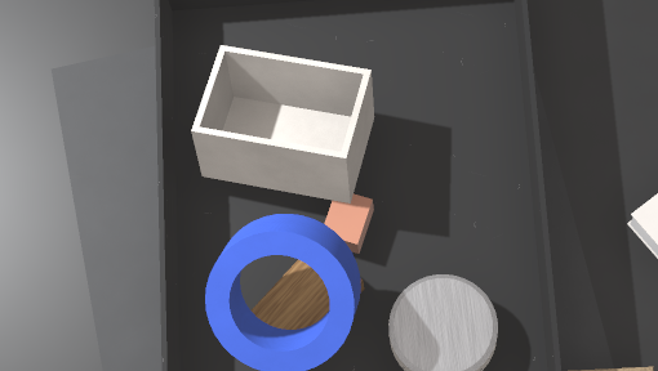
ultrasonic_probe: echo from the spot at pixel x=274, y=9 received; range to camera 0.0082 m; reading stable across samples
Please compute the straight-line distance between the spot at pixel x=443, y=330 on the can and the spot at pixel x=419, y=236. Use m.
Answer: ~0.09 m
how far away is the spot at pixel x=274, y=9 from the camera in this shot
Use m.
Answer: Roughly 1.42 m. The 0.0082 m figure must have the wrong number or unit.
